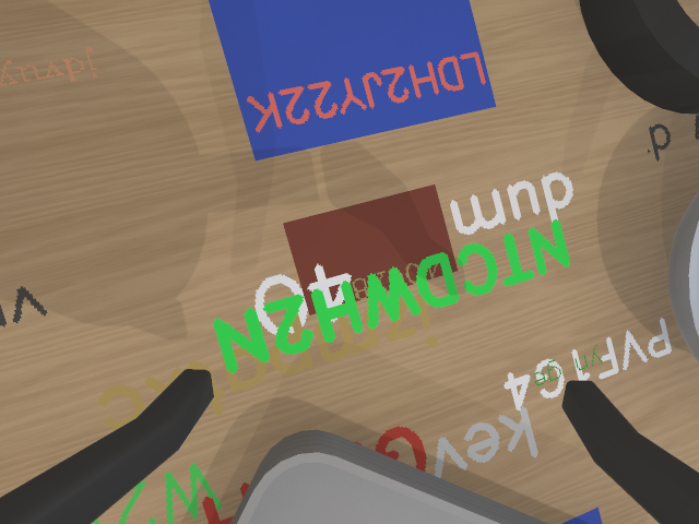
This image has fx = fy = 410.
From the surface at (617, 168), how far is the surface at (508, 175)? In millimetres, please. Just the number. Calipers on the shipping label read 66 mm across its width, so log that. 51
